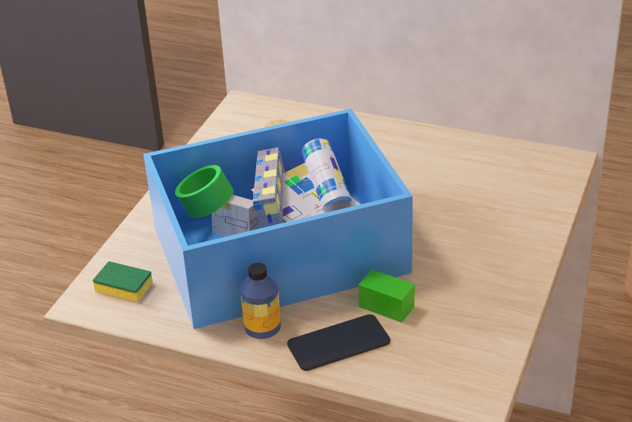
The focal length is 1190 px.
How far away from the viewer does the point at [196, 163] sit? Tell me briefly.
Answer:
Somewhere near 218cm.
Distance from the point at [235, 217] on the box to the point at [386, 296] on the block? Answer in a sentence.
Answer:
That's roughly 33cm.
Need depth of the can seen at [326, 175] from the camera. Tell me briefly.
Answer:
Around 207cm.
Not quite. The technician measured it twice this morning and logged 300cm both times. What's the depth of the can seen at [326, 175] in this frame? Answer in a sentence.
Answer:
The camera is 300cm from the can seen at [326, 175].
